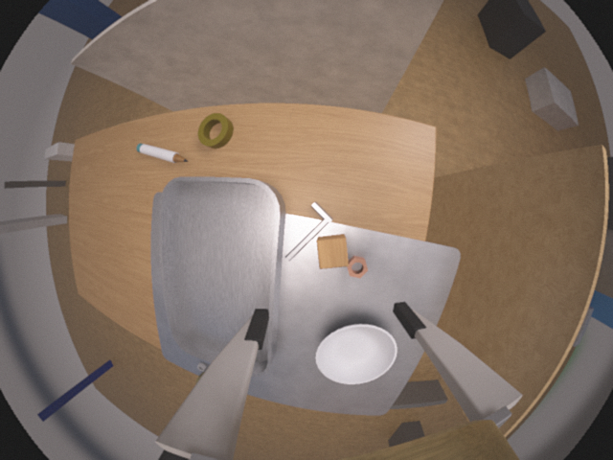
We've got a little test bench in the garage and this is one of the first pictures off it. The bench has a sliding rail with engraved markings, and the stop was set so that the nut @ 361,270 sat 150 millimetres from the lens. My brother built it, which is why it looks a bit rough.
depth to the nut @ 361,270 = 150 millimetres
